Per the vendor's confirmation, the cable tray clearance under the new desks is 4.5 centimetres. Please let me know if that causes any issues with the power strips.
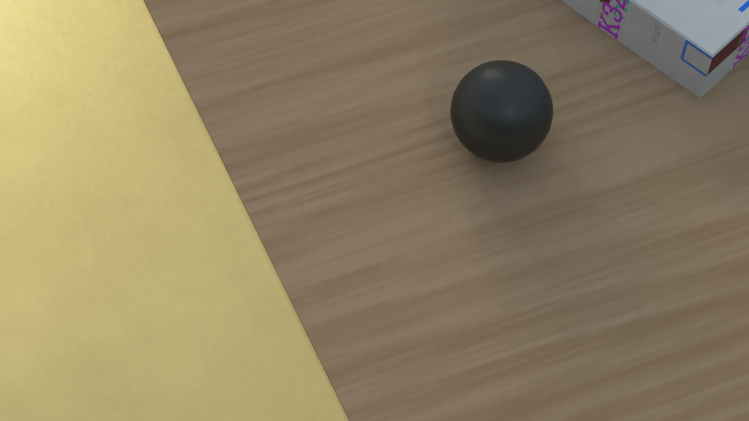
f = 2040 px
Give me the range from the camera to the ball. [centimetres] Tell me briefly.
Depth: 76.9 centimetres.
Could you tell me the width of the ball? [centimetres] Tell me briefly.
Probably around 3.9 centimetres.
